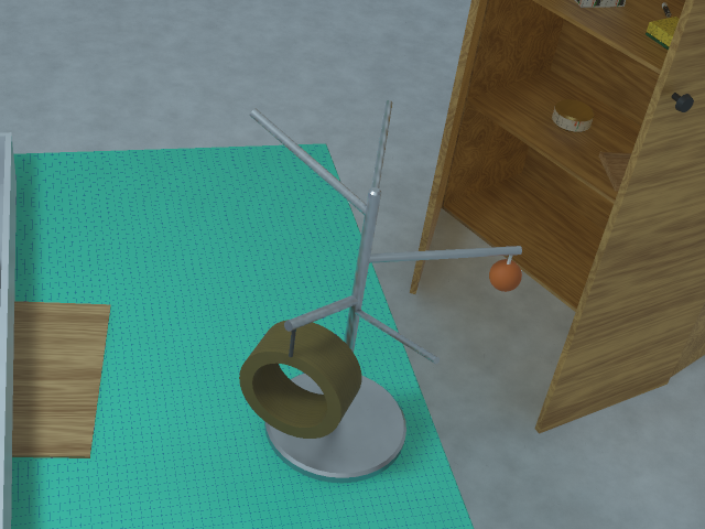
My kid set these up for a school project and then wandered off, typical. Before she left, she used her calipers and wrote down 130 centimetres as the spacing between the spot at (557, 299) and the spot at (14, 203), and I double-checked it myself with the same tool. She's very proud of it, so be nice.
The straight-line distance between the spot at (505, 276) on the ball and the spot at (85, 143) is 169.9 centimetres.
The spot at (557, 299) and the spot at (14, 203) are 130 centimetres apart.
